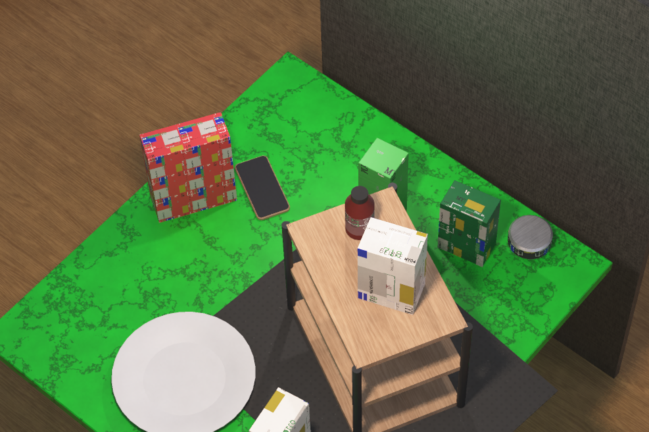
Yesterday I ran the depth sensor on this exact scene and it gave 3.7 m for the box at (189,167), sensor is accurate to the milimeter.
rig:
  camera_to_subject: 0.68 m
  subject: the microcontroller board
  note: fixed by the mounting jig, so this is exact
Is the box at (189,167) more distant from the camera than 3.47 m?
yep

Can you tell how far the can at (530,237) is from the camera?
3.75 m

